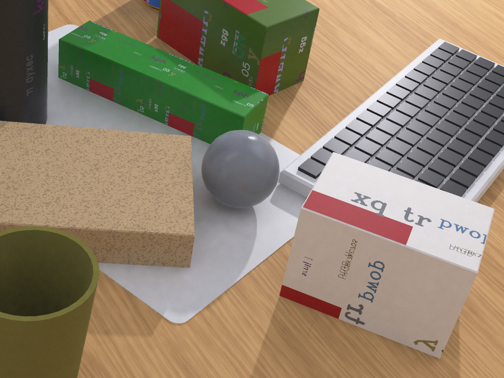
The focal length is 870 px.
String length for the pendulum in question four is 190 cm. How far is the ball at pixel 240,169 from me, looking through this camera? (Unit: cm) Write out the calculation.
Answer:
True span ≈ 5.5 cm
Endpoints: (213, 141), (268, 196)
Span in the image = √((268 - 213)² + (196 - 141)²) = 78 px
Distance = focal length × true span / span in the image = 870 × 5.5 / 78 = 61.3 cm
